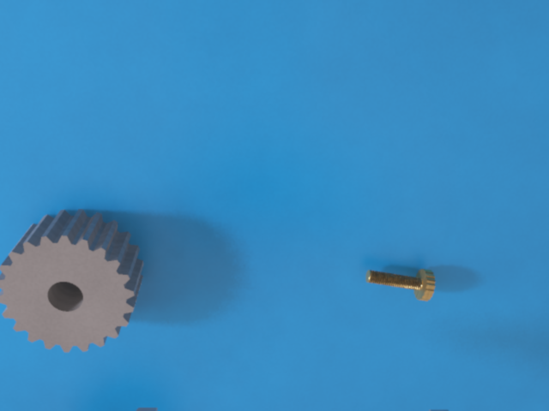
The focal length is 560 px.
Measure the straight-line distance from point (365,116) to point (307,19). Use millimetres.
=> About 31 mm
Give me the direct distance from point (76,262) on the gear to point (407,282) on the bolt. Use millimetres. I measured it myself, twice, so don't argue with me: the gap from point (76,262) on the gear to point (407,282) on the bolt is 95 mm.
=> 95 mm
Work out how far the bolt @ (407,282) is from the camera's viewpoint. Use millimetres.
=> About 170 mm
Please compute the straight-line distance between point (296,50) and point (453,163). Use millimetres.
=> About 56 mm
